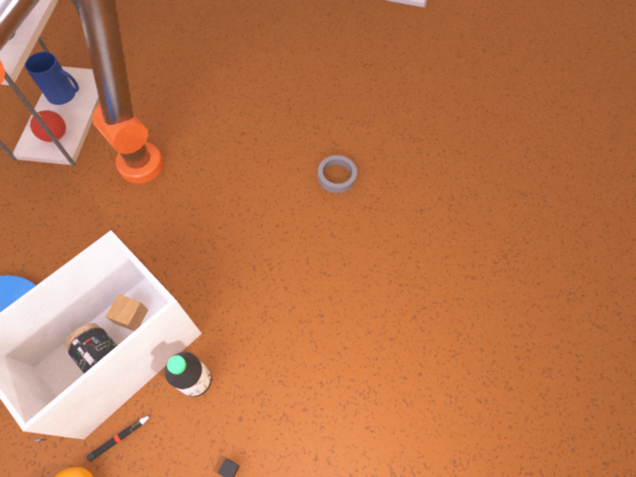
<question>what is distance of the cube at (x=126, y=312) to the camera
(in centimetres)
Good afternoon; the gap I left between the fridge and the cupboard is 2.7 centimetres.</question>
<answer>98.6 centimetres</answer>
